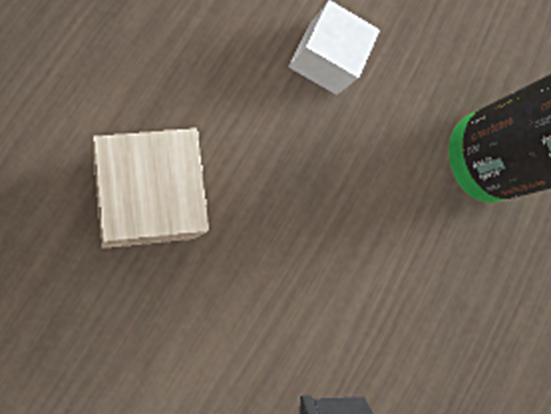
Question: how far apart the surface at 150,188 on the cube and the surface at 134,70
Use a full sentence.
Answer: The straight-line distance between the surface at 150,188 on the cube and the surface at 134,70 is 8 cm.

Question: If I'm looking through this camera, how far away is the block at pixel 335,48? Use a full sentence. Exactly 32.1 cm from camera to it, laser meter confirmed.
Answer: Seen from the camera, the block at pixel 335,48 lies at a depth of 32.1 cm.

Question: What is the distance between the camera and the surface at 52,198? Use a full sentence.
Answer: The surface at 52,198 sits 30.3 cm from the camera.

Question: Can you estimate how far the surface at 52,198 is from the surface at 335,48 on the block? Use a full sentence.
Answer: A straight line from the surface at 335,48 on the block to the surface at 52,198 would be 16 cm long.

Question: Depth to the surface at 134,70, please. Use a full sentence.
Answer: The distance from the camera to the surface at 134,70 is 32.3 cm.

